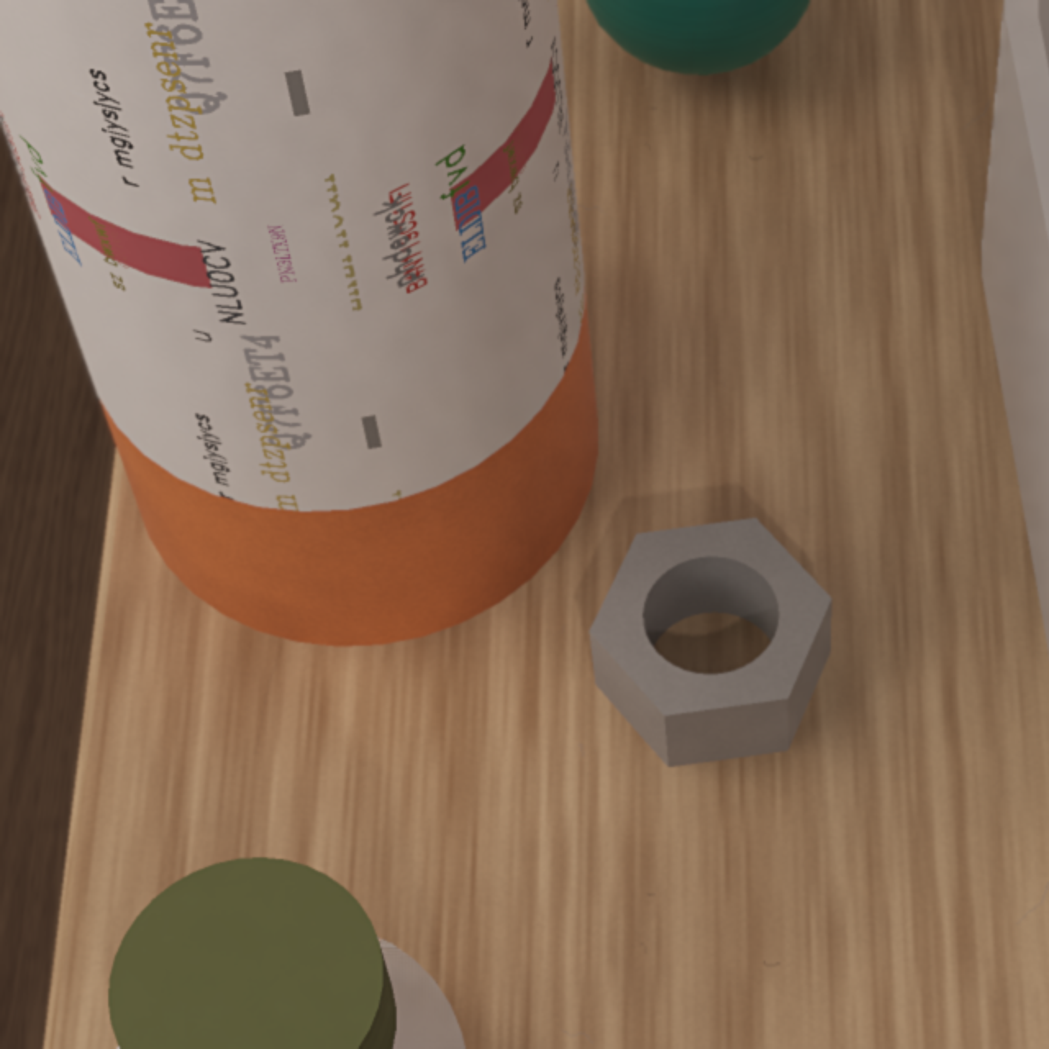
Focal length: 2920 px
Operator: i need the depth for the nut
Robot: Depth: 17.9 inches.
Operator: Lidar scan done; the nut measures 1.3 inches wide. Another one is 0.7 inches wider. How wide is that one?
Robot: That comes to 2 inches.
